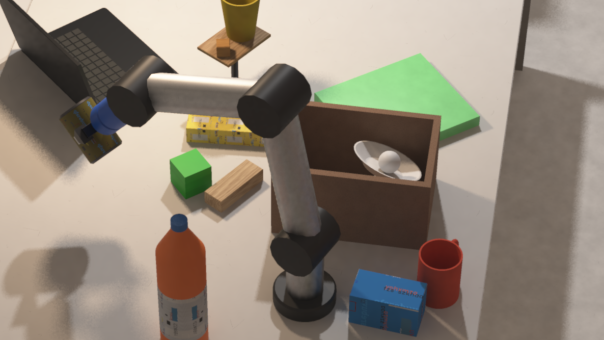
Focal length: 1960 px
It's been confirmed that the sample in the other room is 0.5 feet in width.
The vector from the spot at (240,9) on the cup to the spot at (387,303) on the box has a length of 2.4 feet.
